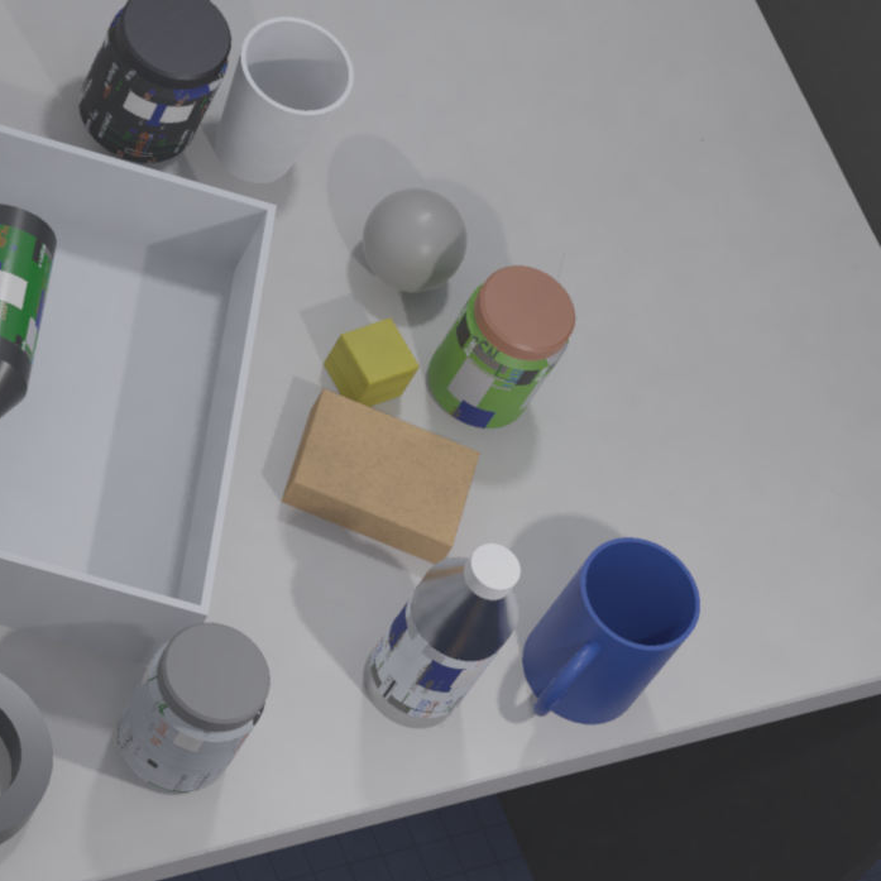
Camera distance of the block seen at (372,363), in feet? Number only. 8.6
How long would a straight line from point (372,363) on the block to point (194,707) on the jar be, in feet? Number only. 1.1
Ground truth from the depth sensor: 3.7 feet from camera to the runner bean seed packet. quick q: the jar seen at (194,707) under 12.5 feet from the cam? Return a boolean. true
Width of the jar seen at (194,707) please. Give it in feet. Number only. 0.2
